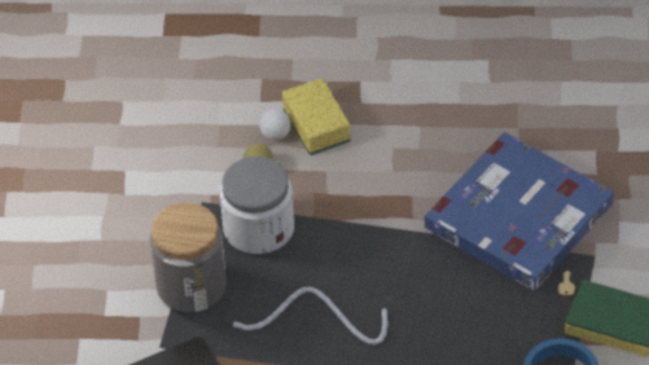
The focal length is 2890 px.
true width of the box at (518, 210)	0.18m
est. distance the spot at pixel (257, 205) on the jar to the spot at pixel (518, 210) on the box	0.34m
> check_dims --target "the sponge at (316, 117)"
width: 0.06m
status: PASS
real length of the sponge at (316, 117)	0.09m
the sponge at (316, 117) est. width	0.06m
